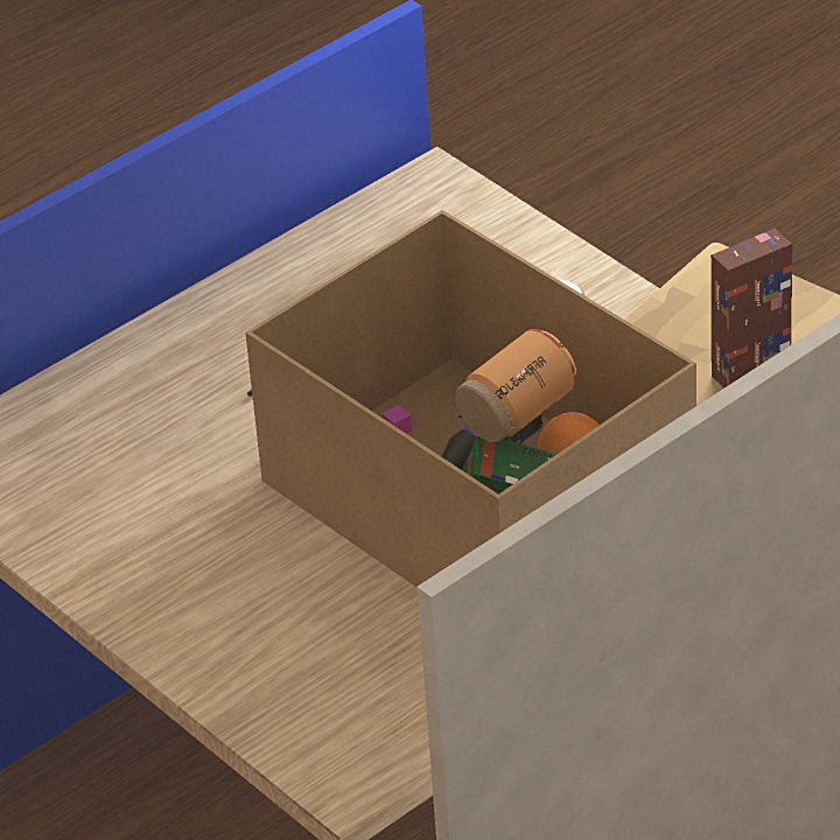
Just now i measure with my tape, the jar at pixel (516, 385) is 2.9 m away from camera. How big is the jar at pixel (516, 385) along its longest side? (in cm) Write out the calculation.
Depth ≈ 290.0 cm, as given
Endpoints: (466, 424), (564, 348)
Apparent span = √((564 - 466)² + (424 - 348)²) = 124 px
Focal length ≈ 3730 px
Real span = depth · apparent span / focal length = 290.0 · 124 / 3730 = 9.6 cm
